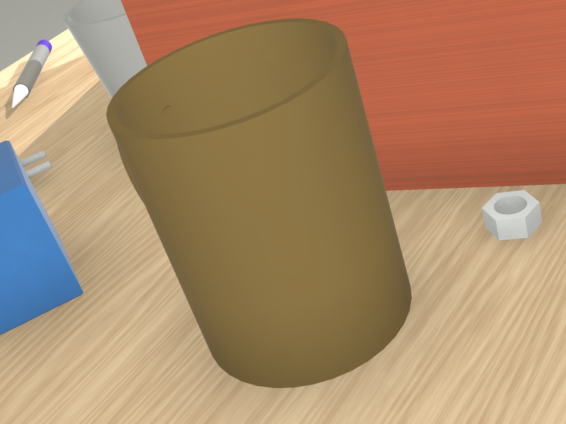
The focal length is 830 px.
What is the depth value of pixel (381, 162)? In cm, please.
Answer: ~37.7 cm
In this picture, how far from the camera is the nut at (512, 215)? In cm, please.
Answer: ~32.6 cm
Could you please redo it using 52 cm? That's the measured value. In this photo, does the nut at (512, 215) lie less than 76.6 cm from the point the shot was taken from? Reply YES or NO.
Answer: YES
